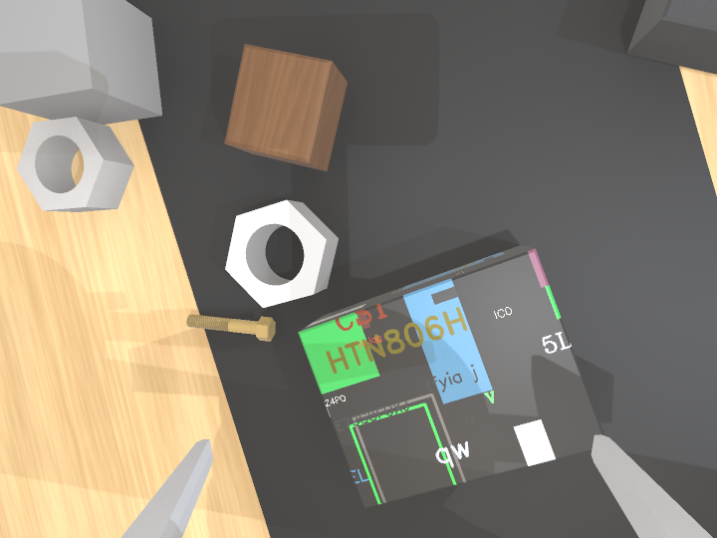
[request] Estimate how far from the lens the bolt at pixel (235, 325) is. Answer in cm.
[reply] 20.8 centimeters
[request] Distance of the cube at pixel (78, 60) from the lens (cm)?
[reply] 17.3 centimeters
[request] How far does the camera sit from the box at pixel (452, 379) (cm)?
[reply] 16.3 centimeters
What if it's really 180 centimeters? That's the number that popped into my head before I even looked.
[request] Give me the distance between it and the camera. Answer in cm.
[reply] 16.3 centimeters
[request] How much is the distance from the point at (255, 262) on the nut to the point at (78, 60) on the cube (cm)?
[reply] 9.8 centimeters
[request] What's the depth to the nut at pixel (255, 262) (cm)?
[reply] 19.9 centimeters
